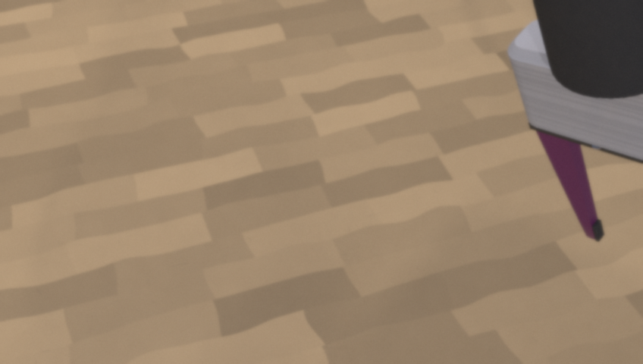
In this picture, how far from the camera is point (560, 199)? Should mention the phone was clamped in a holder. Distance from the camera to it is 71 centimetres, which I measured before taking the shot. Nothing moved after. 71 centimetres
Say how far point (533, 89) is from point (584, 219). about 12 centimetres
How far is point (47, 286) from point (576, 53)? about 45 centimetres
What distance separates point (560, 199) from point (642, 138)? about 33 centimetres
